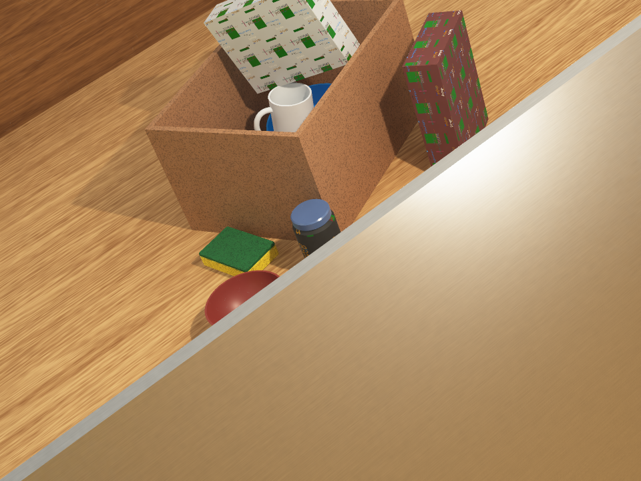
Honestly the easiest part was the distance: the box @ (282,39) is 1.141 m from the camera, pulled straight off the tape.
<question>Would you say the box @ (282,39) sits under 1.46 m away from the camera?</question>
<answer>yes</answer>
